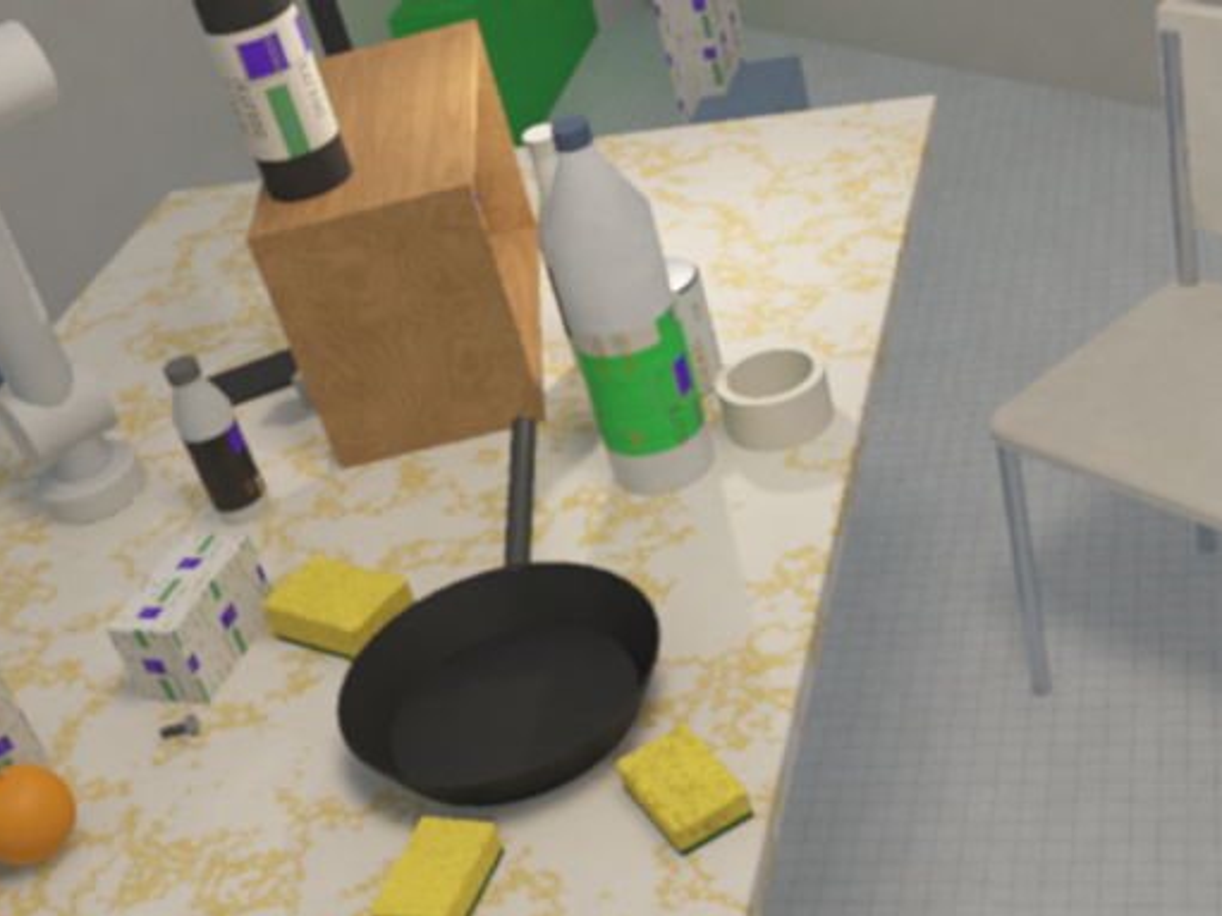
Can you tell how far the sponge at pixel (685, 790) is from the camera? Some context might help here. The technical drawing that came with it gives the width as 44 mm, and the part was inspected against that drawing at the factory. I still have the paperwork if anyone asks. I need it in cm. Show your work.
Real size ≈ 4.4 cm (your figure)
Edges: (651, 818), (719, 761)
Size in pixels = √((719 - 651)² + (818 - 761)²) = 89 px
Focal length ≈ 1830 px
Distance = focal length × real size / size in pixels = 1830 × 4.4 / 89 = 90.5 cm
